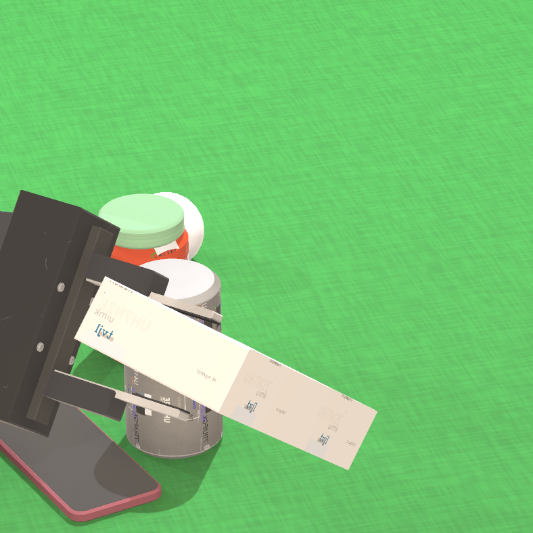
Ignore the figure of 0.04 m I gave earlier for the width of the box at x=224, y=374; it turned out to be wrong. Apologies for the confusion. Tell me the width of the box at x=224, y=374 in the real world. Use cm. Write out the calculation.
Depth ≈ 175.1 cm
Endpoints: (209, 408), (241, 343)
Size in pixels = √((241 - 209)² + (408 - 343)²) = 72 px
Focal length ≈ 3510 px
Real size = depth × size in pixels / focal length = 175.1 × 72 / 3510 = 3.6 cm
